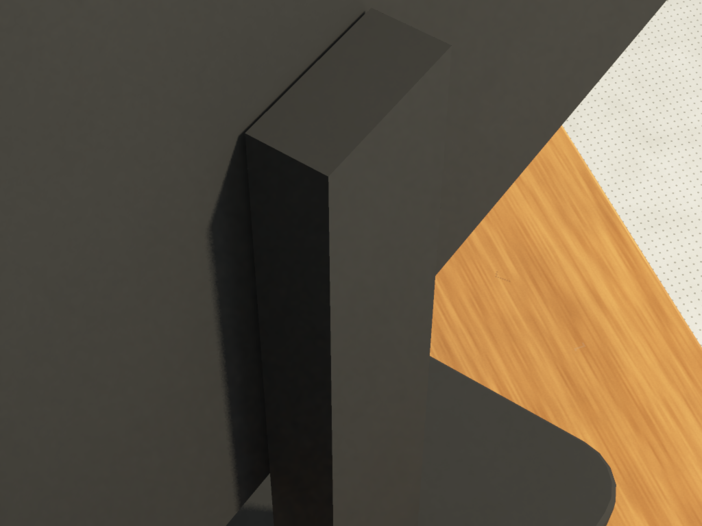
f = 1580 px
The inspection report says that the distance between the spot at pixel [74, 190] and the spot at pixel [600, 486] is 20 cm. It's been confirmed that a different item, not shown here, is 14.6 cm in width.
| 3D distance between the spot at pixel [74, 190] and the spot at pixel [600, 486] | 20 cm. |
